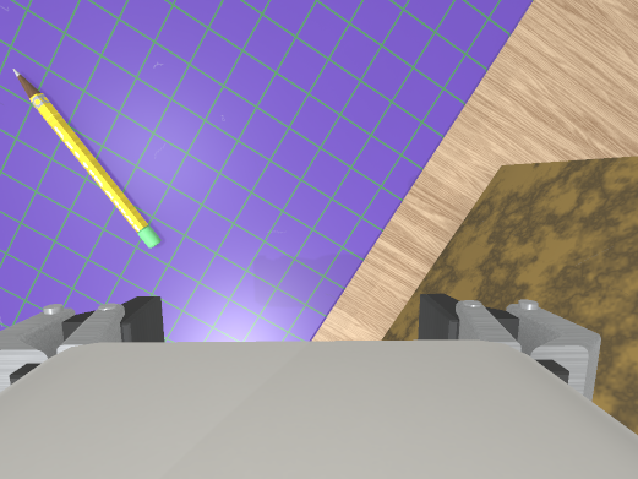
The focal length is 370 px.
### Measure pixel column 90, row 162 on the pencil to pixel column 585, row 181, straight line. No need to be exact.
68 centimetres

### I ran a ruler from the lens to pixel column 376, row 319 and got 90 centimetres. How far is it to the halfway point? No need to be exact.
45 centimetres

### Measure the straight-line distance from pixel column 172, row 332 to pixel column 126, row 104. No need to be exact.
15 centimetres

